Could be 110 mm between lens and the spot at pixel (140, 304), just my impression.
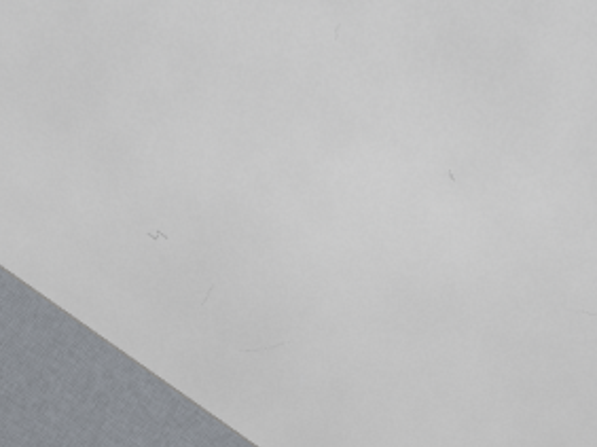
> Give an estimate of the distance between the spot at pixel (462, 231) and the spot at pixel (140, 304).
approx. 73 mm
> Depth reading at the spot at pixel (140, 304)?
approx. 198 mm
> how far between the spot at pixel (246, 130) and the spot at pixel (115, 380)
approx. 1025 mm
